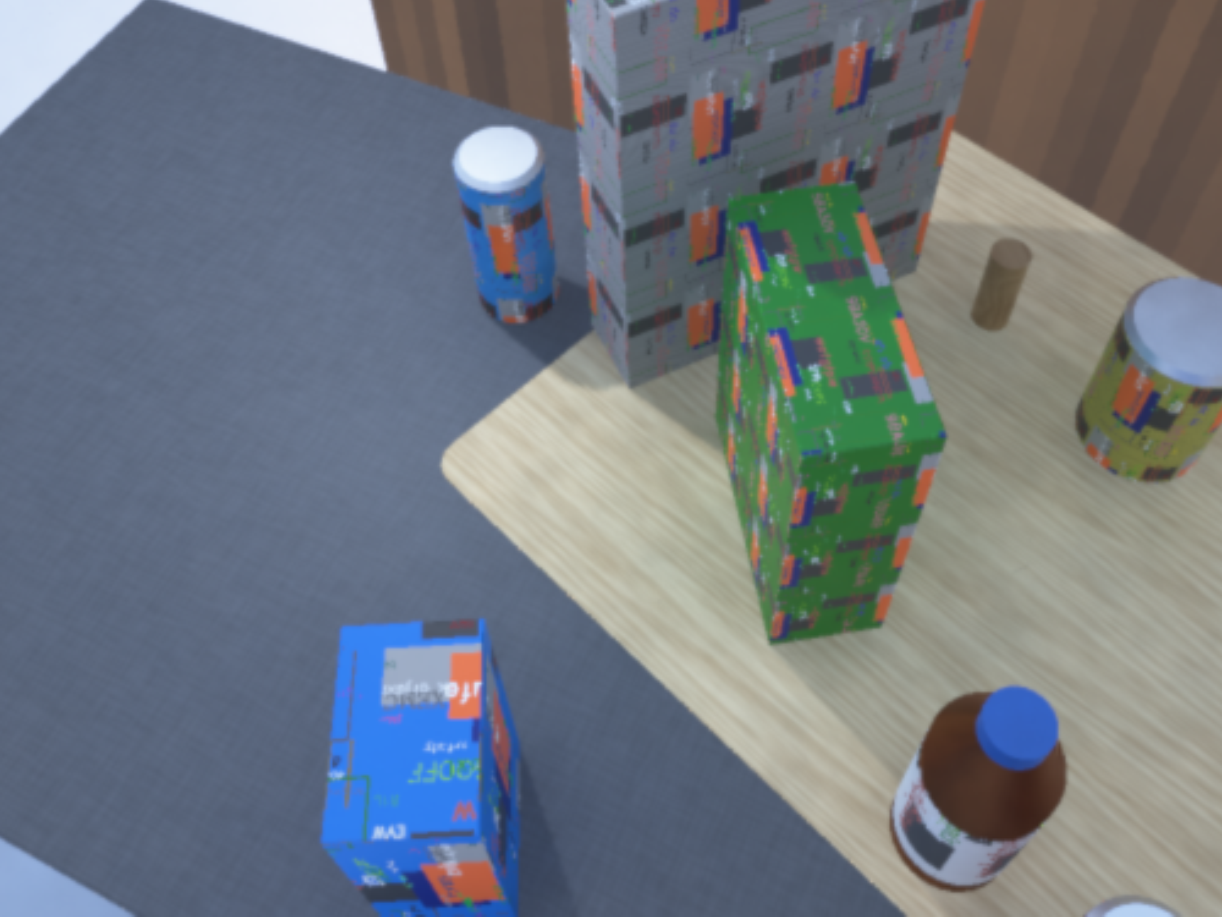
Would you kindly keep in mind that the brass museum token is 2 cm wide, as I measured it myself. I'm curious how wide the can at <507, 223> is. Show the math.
Distance from the camera ≈ 75.3 cm
Edges: (466, 229), (551, 220)
Size in the image = √((551 − 466)² + (229 − 220)²) = 85 px
Focal length ≈ 1250 px
Actual size = distance from the camera × size in the image ÷ focal length = 75.3 × 85 ÷ 1250 = 5.1 cm
